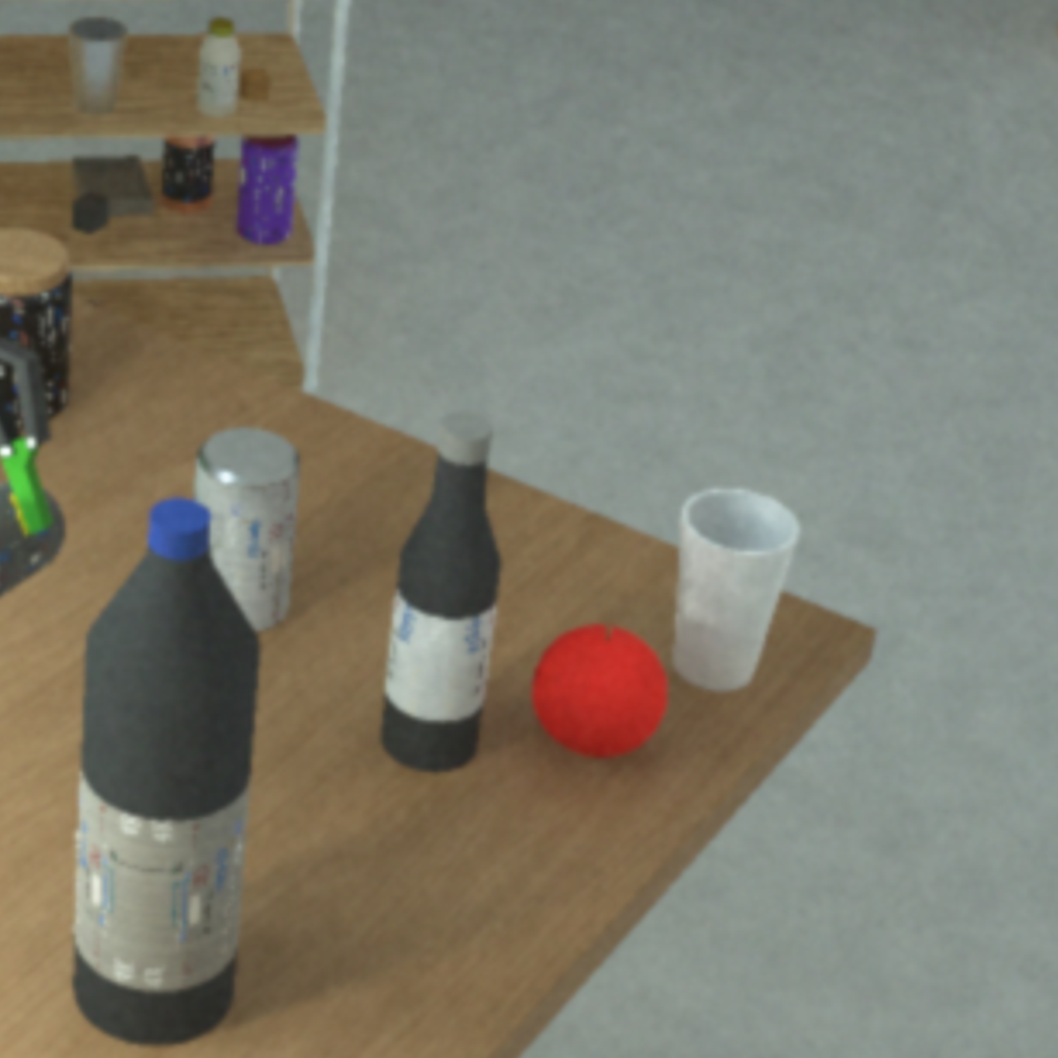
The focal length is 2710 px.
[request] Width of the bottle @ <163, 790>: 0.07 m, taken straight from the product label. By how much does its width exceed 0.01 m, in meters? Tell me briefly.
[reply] It works out to 0.06 m.
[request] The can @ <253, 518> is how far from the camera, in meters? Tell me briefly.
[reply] The range from the camera to the can @ <253, 518> is 1.4 m.
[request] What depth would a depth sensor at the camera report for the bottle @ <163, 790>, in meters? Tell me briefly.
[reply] The camera sees the bottle @ <163, 790> at a depth of 1.11 m.
